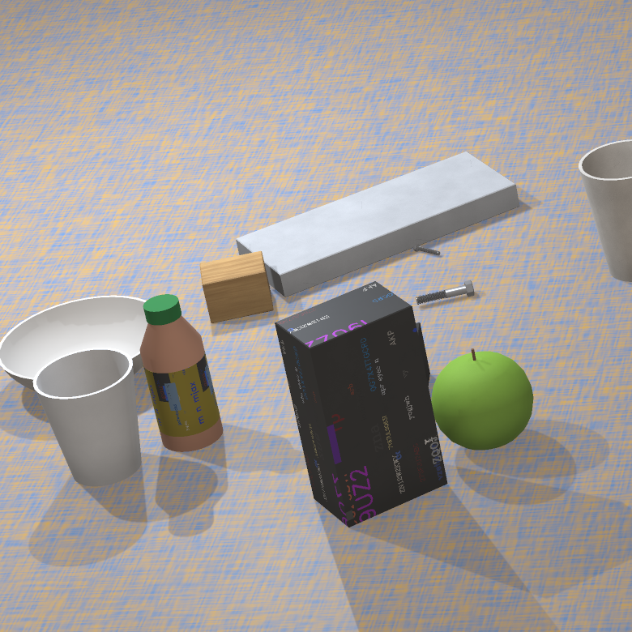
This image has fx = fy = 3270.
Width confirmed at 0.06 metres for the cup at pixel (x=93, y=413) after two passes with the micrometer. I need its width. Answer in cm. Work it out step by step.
Actual size = 6.0 cm (as stated)
There's nothing to calculate: the width is 6.0 cm.
